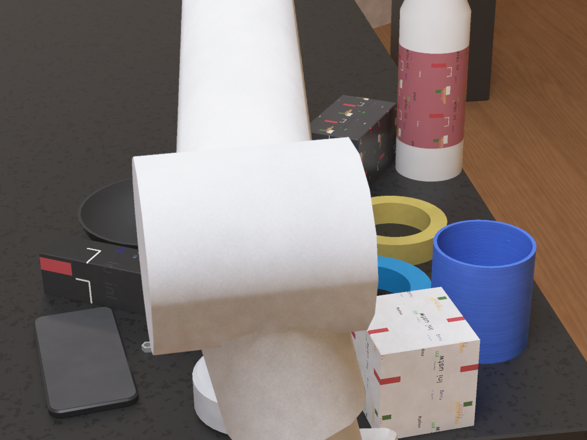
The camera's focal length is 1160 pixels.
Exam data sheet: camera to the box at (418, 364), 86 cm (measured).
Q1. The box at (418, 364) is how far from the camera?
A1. 86 cm

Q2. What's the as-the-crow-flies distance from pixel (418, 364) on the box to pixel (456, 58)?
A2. ~47.6 cm

